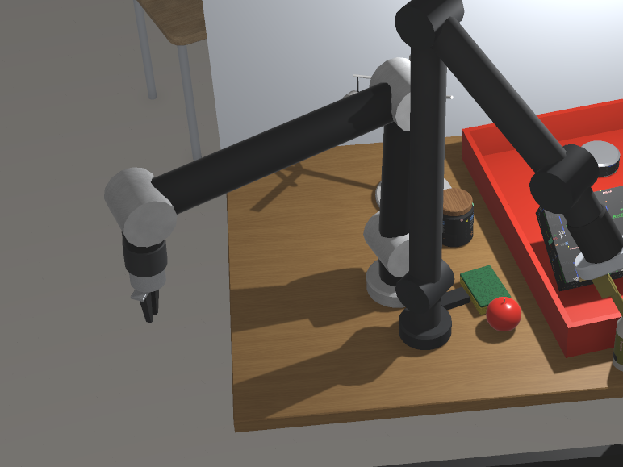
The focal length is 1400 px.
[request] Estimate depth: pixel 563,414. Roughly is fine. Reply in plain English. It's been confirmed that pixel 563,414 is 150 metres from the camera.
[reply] It looks closer to 3.5 metres, so I'd double-check that 150 metres.
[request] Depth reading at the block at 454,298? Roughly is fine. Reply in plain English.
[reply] About 2.6 metres from the camera.
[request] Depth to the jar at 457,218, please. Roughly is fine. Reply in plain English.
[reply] Its depth is about 2.7 metres.
